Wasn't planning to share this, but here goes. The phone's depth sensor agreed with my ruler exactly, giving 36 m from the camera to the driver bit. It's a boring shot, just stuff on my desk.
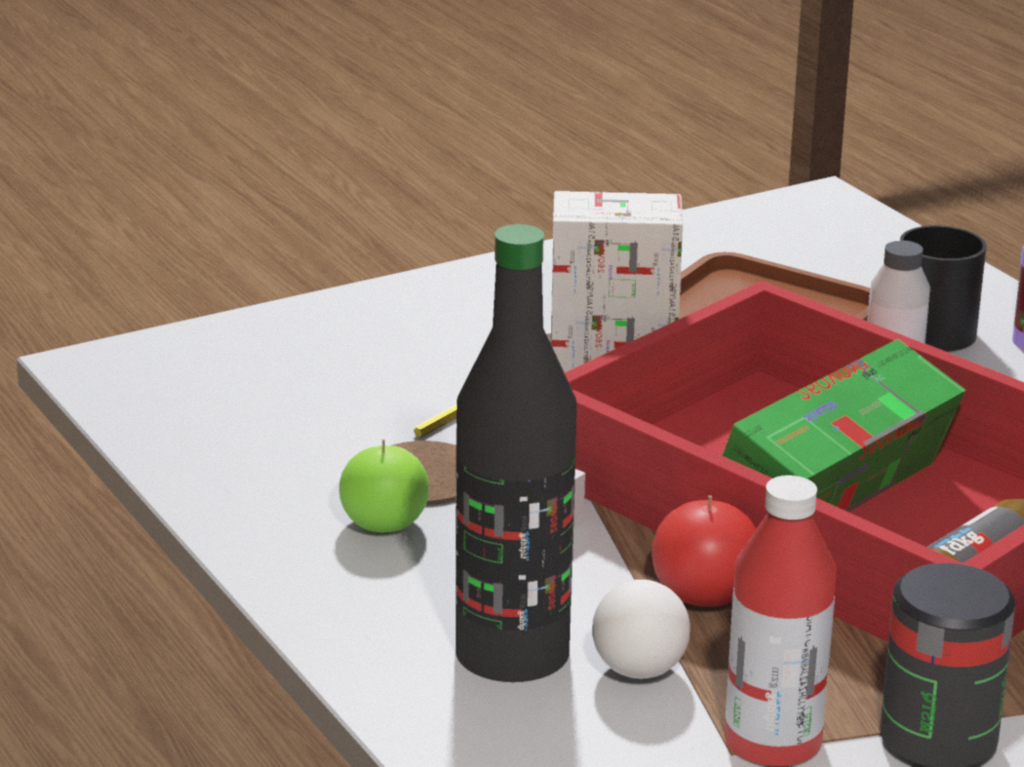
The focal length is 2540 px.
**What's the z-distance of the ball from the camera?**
1.62 m.

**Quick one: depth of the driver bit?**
36 m can't be right. It looks like about 1.95 m.

